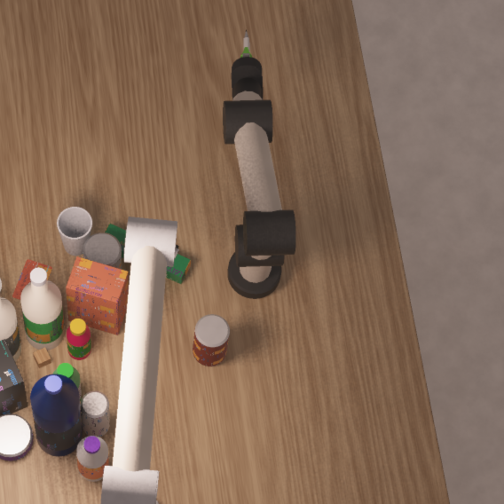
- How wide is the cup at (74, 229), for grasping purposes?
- 0.06 m
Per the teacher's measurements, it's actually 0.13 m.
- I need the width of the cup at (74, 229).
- 0.13 m
